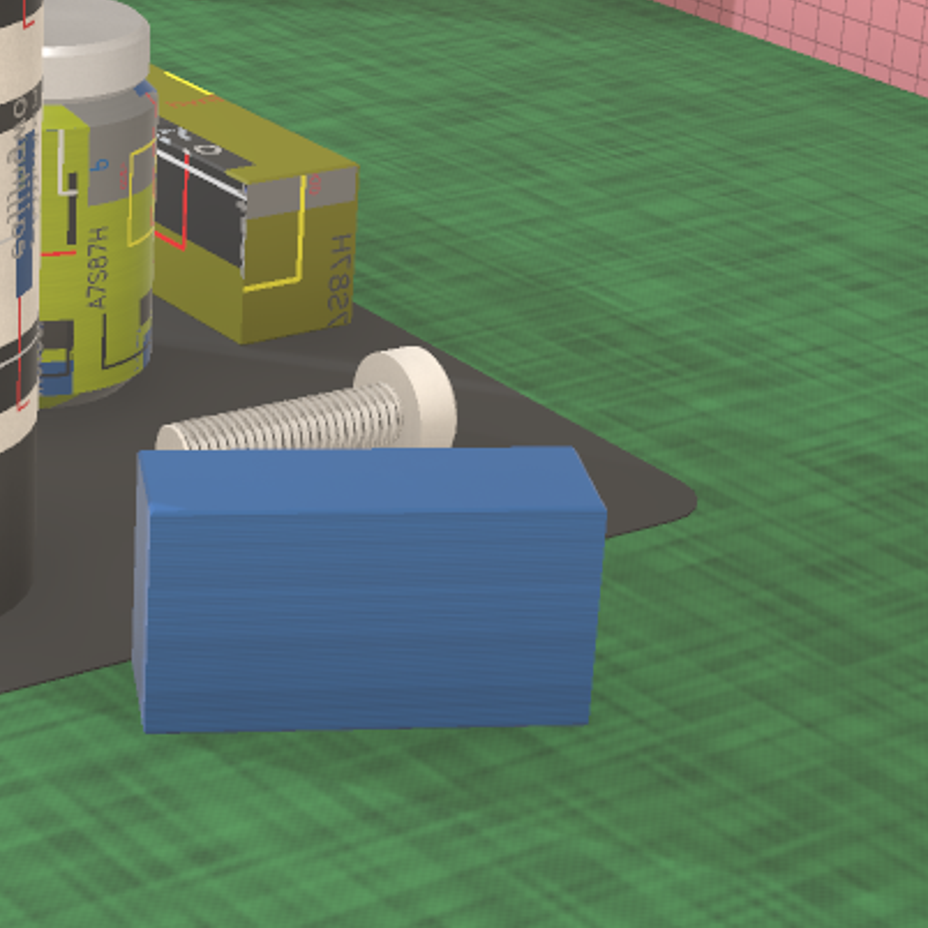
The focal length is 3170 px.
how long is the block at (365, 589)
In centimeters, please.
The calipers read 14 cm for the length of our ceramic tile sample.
10 cm
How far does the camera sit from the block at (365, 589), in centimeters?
65 cm
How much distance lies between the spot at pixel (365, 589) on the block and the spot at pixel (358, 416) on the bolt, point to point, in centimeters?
13 cm
